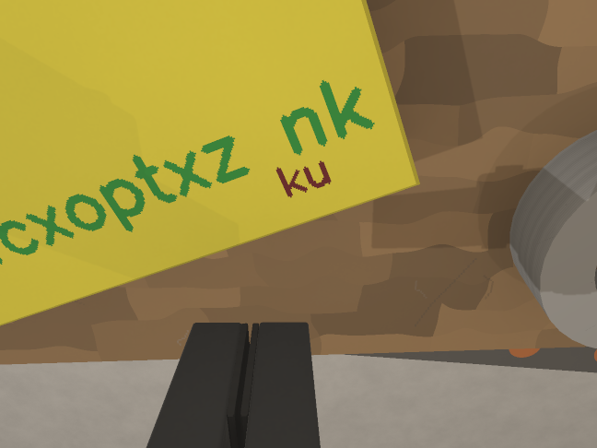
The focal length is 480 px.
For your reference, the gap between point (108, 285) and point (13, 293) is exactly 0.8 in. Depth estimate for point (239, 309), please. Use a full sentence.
Seen from the camera, point (239, 309) lies at a depth of 5 in.

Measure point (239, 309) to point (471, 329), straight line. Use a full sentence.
A string stretched from point (239, 309) to point (471, 329) would measure 2.5 in.

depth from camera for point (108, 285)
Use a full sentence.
In camera coordinates, point (108, 285) has a depth of 3.9 in.

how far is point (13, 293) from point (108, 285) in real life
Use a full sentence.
Between point (108, 285) and point (13, 293), the distance is 0.8 in.

